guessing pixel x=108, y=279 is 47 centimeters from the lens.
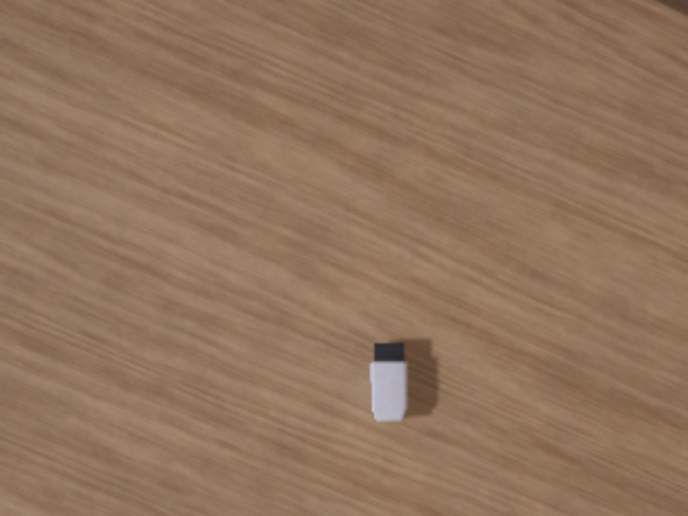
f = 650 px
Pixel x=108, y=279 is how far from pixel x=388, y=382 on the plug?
14.1 centimeters
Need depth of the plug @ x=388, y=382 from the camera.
29.9 centimeters
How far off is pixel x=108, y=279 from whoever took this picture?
33 centimeters
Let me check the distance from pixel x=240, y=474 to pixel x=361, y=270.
11.2 centimeters
